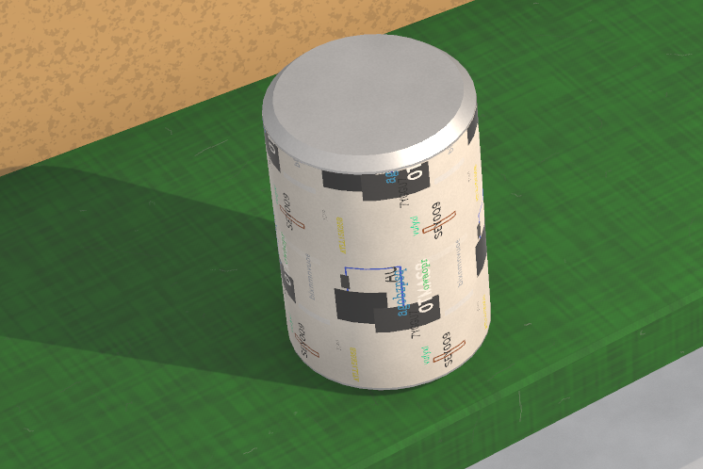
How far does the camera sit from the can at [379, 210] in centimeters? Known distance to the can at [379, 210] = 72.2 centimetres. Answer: 72.2 centimetres
